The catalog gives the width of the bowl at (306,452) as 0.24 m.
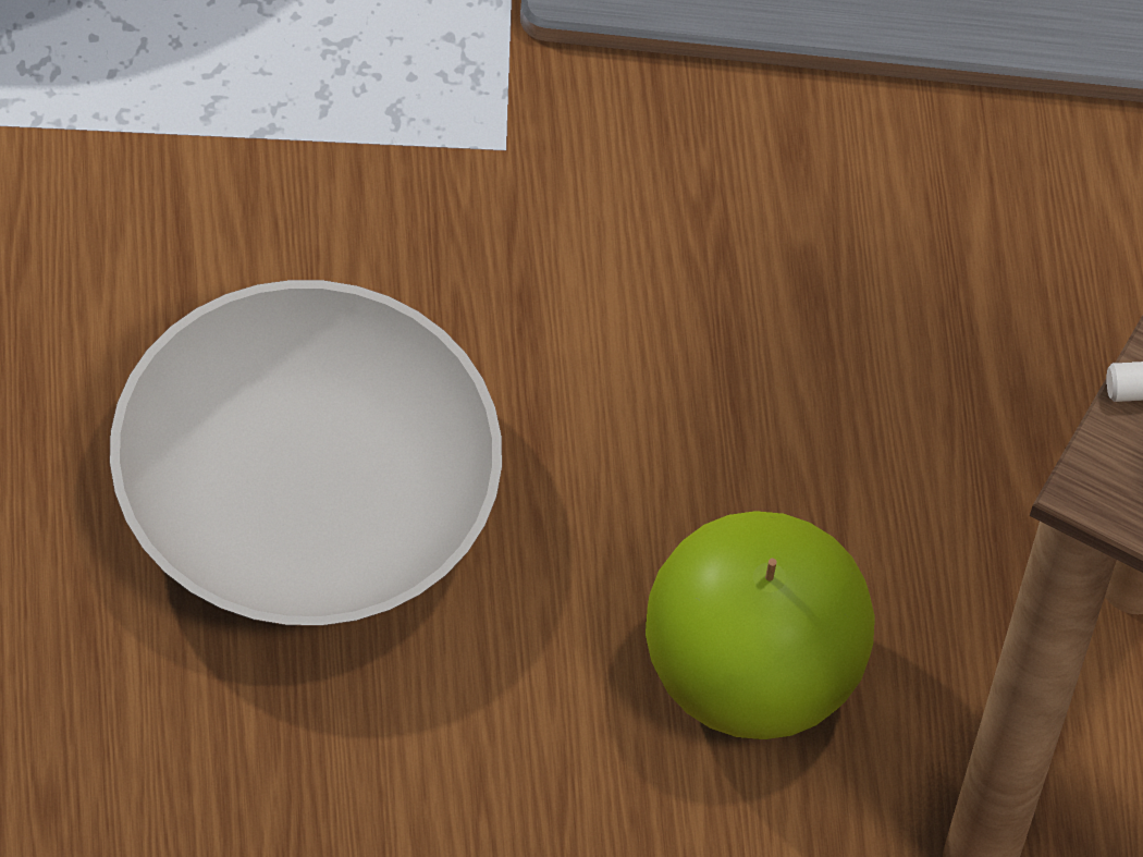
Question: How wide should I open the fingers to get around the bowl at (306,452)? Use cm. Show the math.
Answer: True size = 24.0 cm (as stated)
So the width is 24.0 cm.
